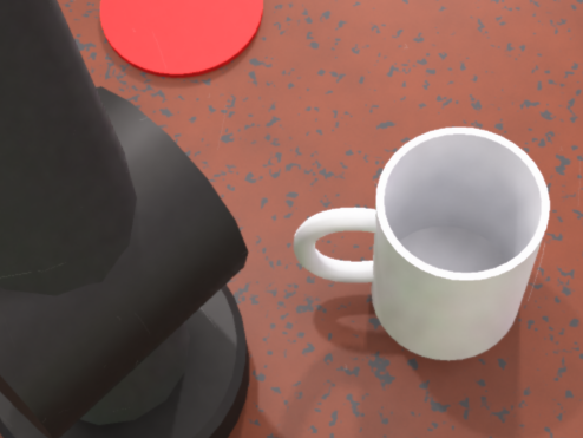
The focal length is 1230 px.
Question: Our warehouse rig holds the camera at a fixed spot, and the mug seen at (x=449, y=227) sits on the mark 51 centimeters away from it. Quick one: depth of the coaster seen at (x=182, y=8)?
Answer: 56.5 centimeters

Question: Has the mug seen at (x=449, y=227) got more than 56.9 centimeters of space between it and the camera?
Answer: no

